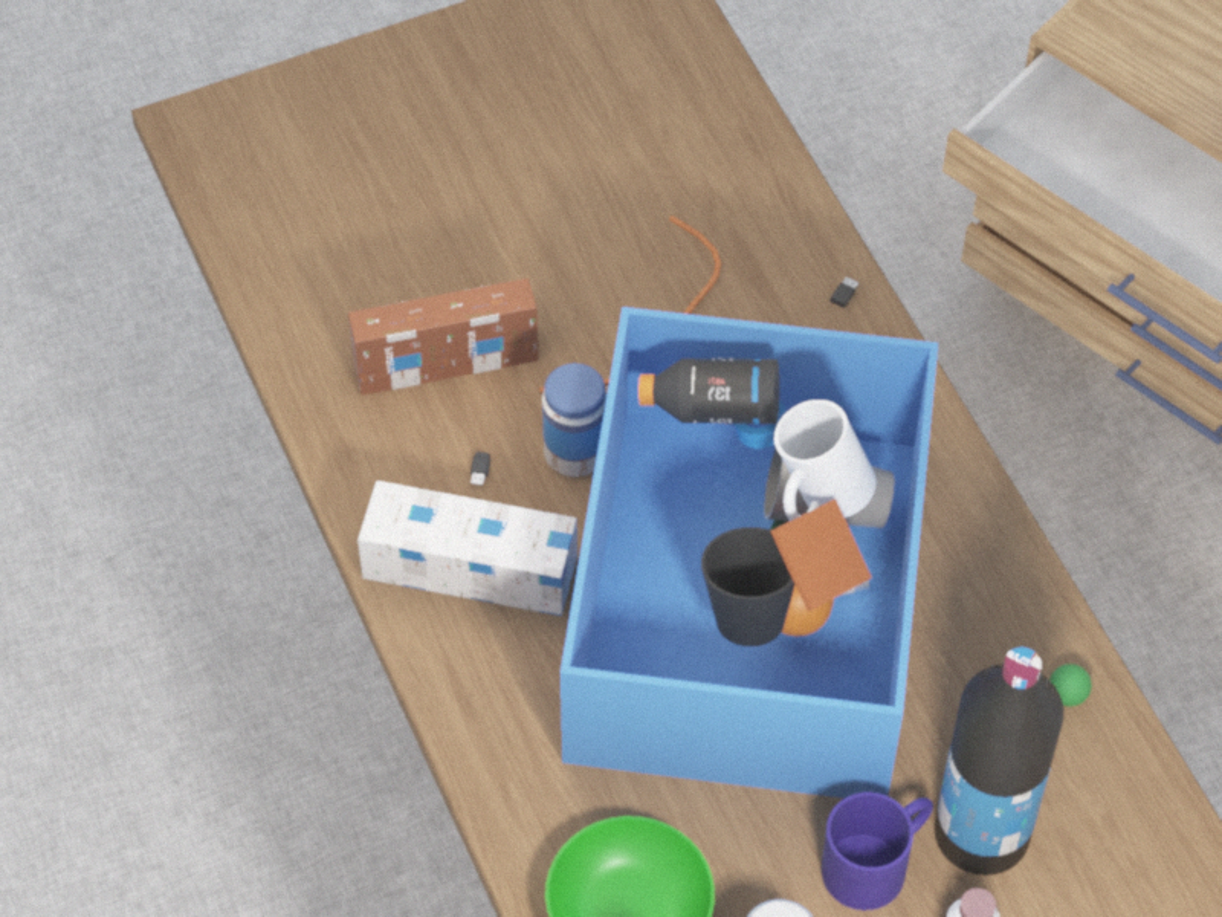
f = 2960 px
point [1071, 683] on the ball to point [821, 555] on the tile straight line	0.27 metres
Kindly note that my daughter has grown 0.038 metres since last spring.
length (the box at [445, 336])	0.18 metres
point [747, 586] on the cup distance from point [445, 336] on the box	0.41 metres
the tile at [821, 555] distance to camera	2.67 metres
